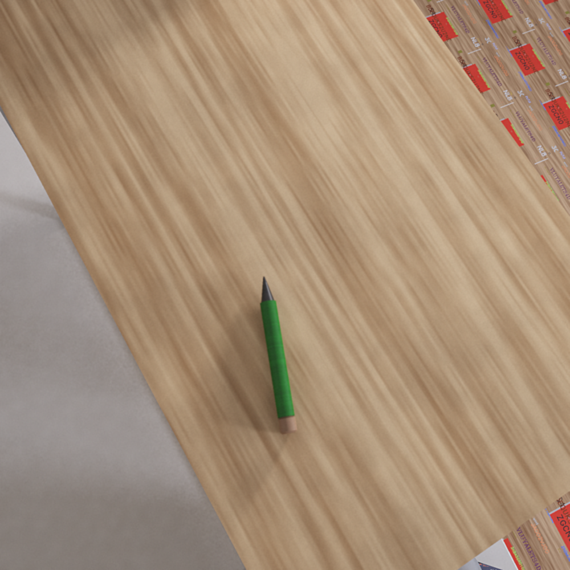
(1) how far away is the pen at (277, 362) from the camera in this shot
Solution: 0.342 meters
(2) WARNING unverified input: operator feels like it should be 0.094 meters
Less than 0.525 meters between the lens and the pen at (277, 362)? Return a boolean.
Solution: true
